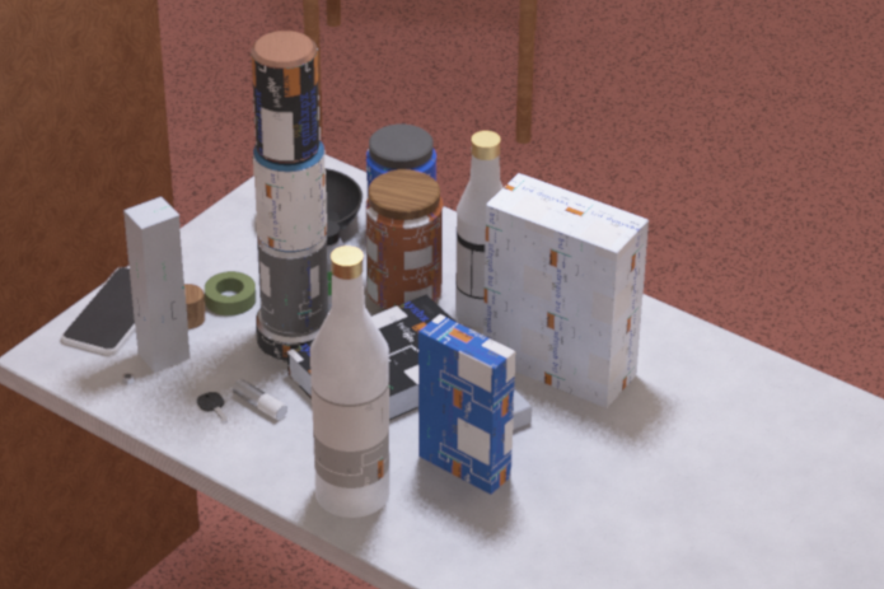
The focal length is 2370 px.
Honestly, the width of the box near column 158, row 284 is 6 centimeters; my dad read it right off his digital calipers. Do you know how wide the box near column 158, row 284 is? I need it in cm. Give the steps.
True size = 6.0 cm, as given
Answer: 6.0 cm
